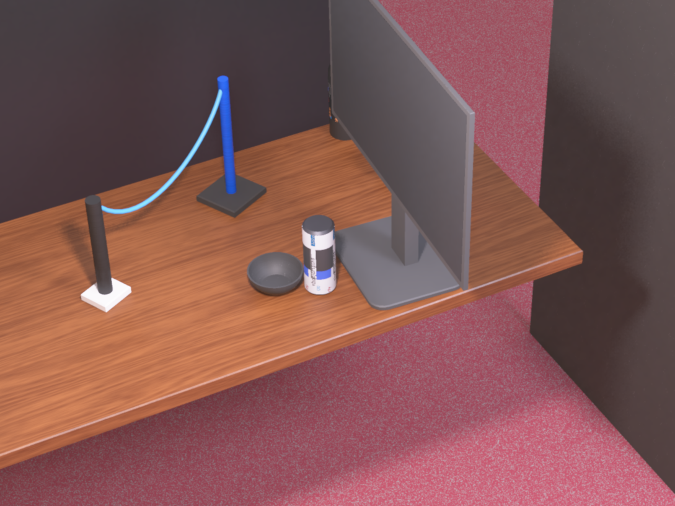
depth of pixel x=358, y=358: 3.7 meters.
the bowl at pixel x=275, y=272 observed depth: 2.8 meters.
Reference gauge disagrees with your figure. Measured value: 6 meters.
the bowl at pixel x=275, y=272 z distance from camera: 6 meters.
